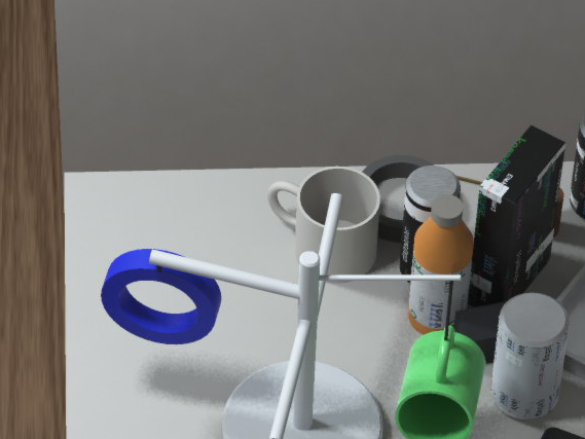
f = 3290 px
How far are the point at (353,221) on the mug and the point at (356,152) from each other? 0.46 m
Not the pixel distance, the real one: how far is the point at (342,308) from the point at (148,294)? 0.19 m
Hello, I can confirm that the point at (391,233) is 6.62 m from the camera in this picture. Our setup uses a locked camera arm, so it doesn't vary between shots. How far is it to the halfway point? 3.31 m
